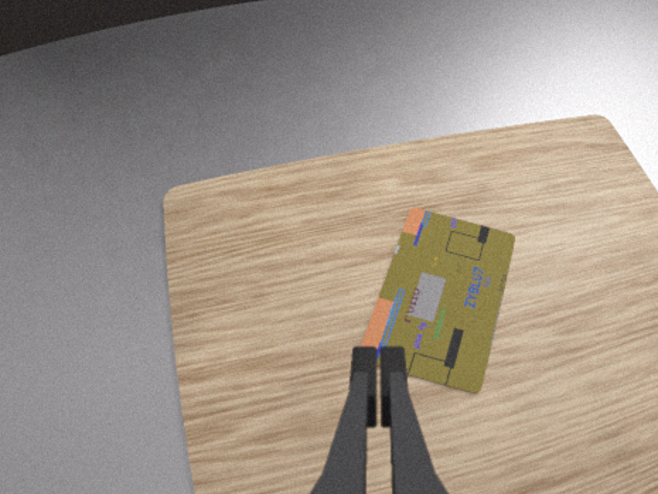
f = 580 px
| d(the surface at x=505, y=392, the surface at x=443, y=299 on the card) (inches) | 2 |
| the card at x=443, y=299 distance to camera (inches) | 10 |
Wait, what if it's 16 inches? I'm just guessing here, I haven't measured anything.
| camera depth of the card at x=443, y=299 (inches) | 10 |
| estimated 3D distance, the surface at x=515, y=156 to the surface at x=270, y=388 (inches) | 7 |
